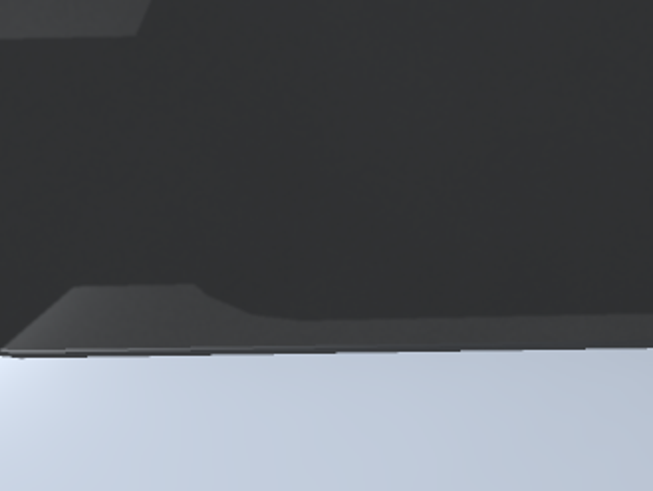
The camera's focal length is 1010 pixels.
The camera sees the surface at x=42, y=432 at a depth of 135 millimetres.
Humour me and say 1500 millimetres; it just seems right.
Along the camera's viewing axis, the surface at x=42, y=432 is 135 millimetres out.
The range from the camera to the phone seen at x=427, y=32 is 107 millimetres.
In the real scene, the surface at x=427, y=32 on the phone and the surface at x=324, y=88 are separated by 13 millimetres, point to point.
